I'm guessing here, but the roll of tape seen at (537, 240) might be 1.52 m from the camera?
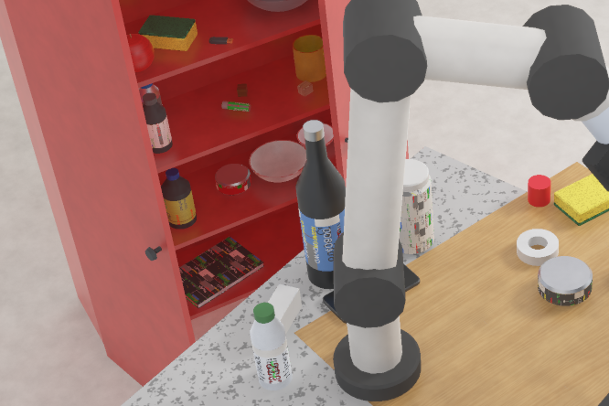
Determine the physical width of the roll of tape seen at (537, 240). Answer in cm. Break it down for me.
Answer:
Depth ≈ 221.6 cm
Edge pixels: (517, 247), (558, 247)
Apparent size = 558 - 517 = 41 px
Focal length ≈ 1370 px
Physical size = depth · apparent size / focal length = 221.6 · 41 / 1370 = 6.6 cm
